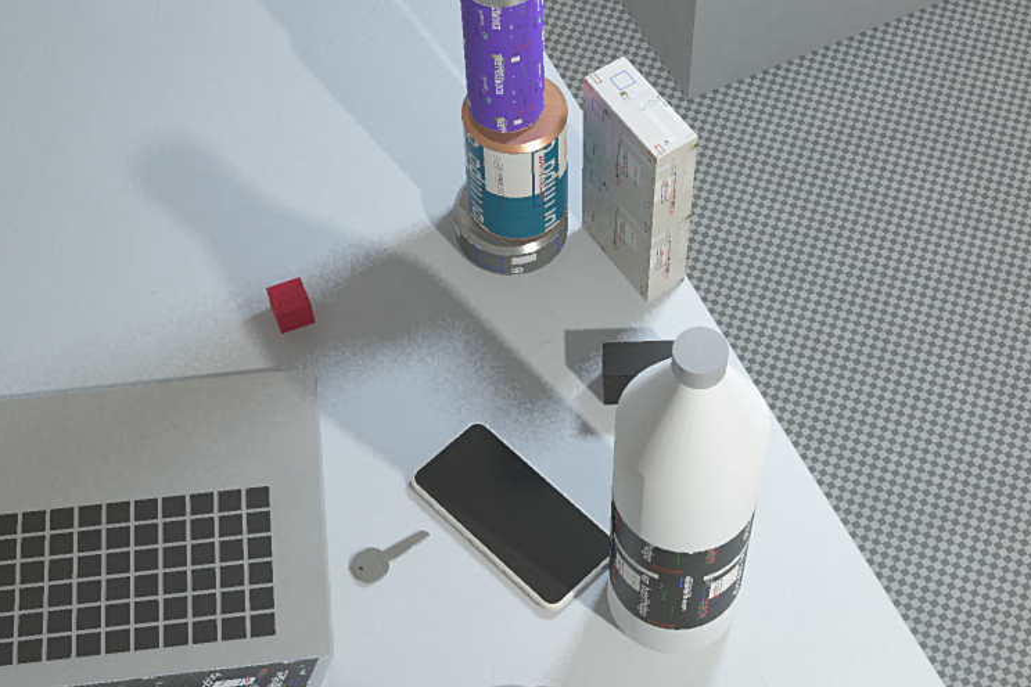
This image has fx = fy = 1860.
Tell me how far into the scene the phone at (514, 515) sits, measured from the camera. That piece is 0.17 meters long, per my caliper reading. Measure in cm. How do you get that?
Actual span ≈ 17.0 cm (from the question)
Opposite edges: (442, 447), (588, 581)
Span in pixels = √((588 - 442)² + (581 - 447)²) = 198 px
Distance = focal length × actual span / span in pixels = 1860 × 17.0 / 198 = 159.7 cm
